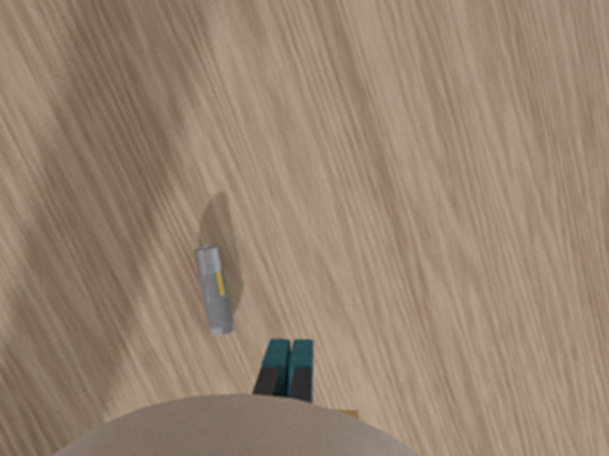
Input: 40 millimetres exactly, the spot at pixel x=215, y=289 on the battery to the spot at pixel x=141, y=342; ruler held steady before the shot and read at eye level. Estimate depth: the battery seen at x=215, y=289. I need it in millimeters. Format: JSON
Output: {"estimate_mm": 197}
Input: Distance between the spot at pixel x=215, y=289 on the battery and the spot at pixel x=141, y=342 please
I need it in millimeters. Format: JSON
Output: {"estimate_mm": 40}
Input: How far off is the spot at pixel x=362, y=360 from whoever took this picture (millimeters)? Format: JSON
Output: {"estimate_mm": 234}
